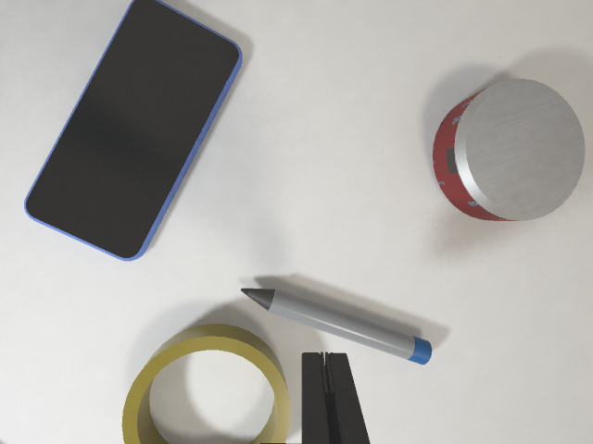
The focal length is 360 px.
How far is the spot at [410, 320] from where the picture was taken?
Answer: The depth of the spot at [410, 320] is 0.237 metres.
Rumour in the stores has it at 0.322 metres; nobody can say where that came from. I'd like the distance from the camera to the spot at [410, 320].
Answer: The camera is separated from the spot at [410, 320] by 0.237 metres.
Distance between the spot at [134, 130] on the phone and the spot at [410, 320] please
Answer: The distance from the spot at [134, 130] on the phone to the spot at [410, 320] is 0.209 metres.
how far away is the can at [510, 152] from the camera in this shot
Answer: Seen from the camera, the can at [510, 152] lies at a depth of 0.207 metres.
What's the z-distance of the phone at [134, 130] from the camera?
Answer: The phone at [134, 130] is at a depth of 0.206 metres.
